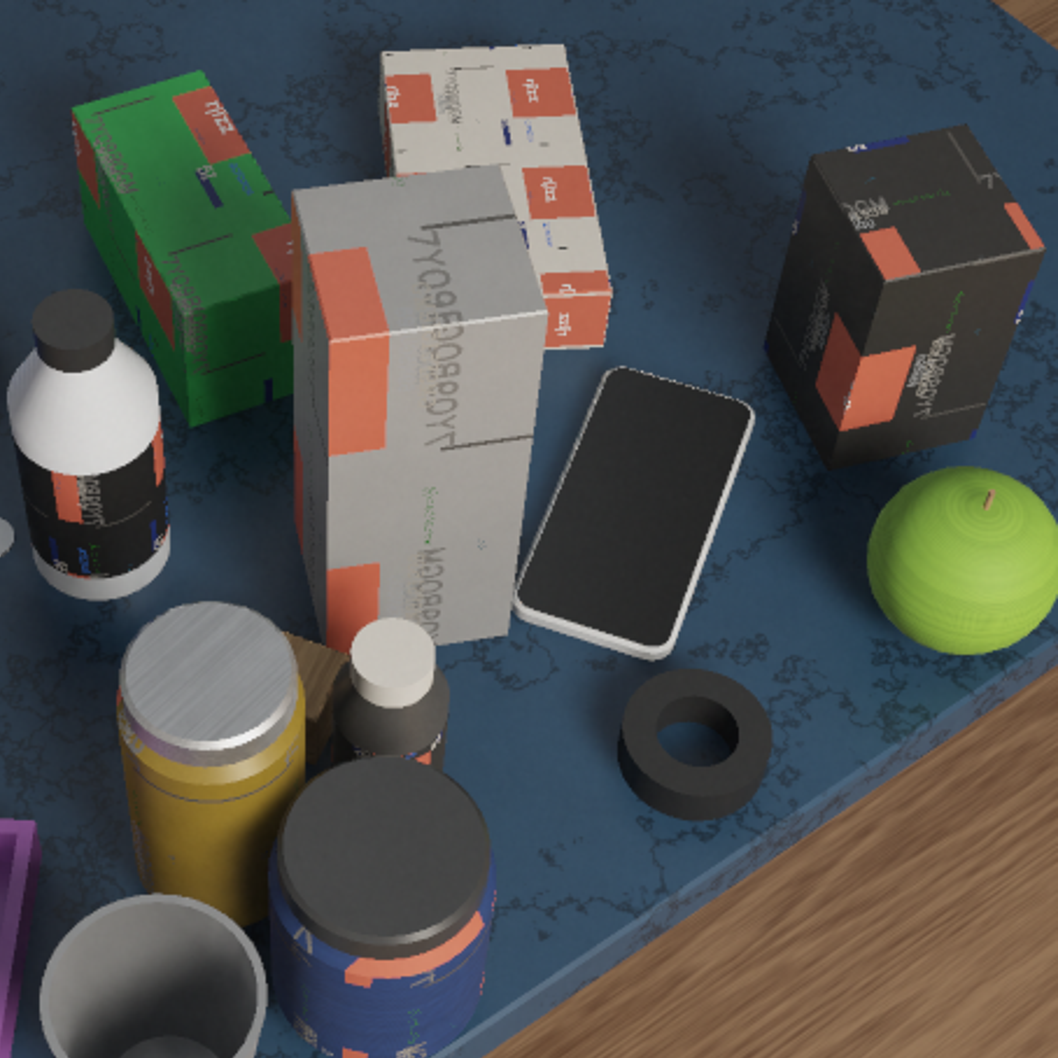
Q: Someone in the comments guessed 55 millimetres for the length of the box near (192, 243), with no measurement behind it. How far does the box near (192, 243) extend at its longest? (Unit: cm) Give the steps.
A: Distance ≈ 97.7 cm
Endpoints: (124, 94), (275, 397)
Apparent span = sqrt((275 - 124)^2 + (397 - 94)^2) = 339 px
Focal length ≈ 2230 px
Real span = distance * apparent span / focal length = 97.7 * 339 / 2230 = 14.9 cm
